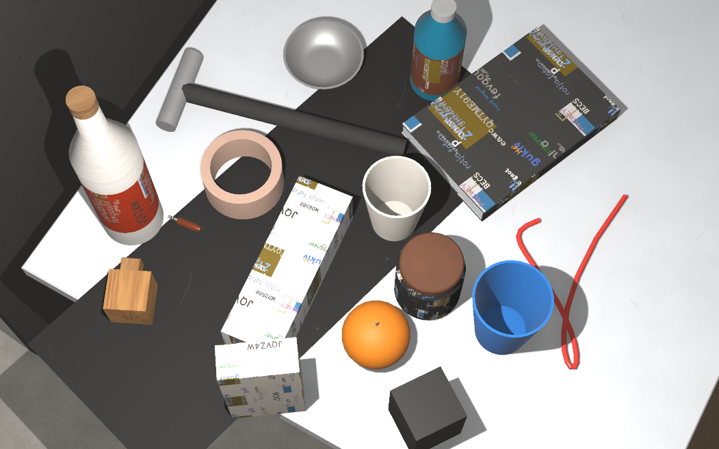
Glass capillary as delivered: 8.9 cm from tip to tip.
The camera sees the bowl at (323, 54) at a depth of 153.1 cm.
